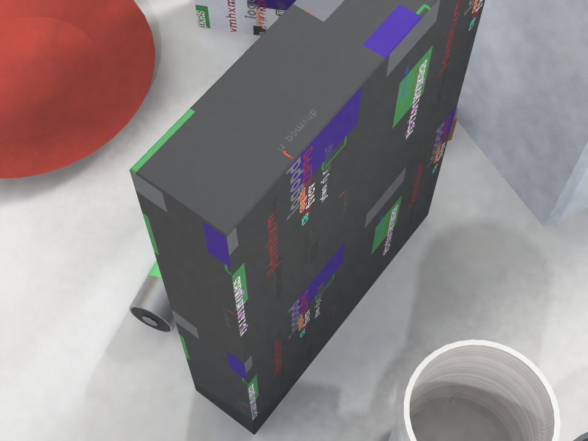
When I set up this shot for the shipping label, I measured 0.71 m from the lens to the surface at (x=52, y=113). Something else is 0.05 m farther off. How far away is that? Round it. That comes to 0.76 m.
